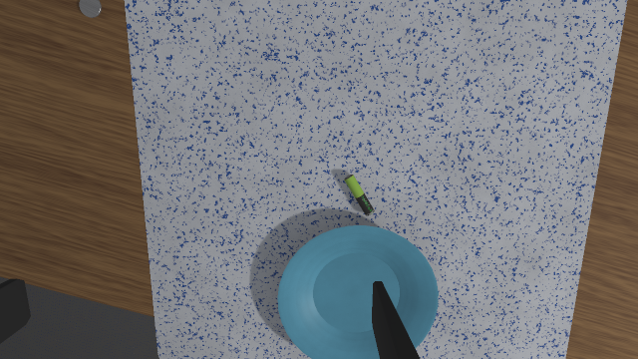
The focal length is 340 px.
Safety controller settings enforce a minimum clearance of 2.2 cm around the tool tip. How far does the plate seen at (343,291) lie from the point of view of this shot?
I'd estimate 36.8 cm.
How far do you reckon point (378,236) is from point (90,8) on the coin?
Around 34.6 cm.
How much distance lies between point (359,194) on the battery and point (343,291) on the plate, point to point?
~10.9 cm
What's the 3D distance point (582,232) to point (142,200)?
Just about 45.7 cm.
